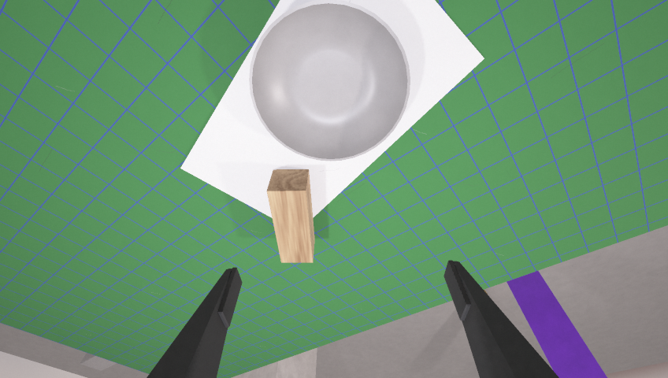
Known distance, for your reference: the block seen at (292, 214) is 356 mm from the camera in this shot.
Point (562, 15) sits 264 mm from the camera.
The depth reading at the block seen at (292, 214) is 356 mm.
